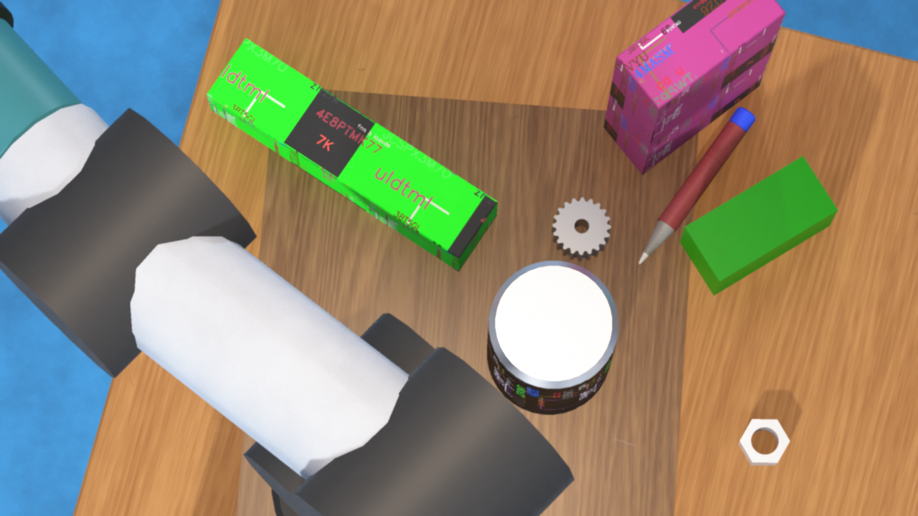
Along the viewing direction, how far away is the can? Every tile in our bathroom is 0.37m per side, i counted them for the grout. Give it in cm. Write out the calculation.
True span ≈ 7.2 cm
Opposite edges: (488, 325), (614, 350)
Apparent span = √((614 - 488)² + (350 - 325)²) = 128 px
Focal length ≈ 3560 px
Depth = focal length · true span / apparent span = 3560 · 7.2 / 128 = 200.2 cm
